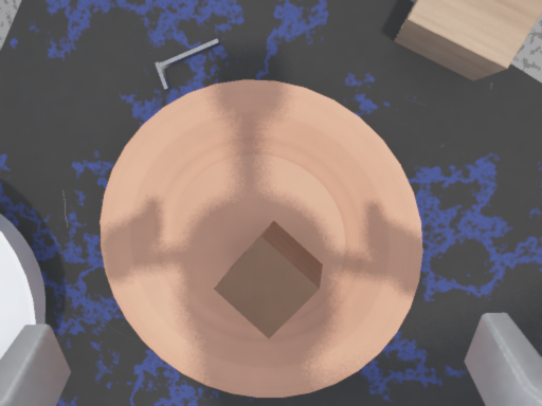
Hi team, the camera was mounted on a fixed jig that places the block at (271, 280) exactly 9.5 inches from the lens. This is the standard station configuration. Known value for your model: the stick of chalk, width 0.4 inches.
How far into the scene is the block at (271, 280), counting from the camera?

9.5 inches

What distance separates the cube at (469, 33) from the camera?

Roughly 7.8 inches

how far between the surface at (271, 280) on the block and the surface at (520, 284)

Roughly 6.4 inches

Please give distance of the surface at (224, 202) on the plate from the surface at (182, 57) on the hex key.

Roughly 3.9 inches

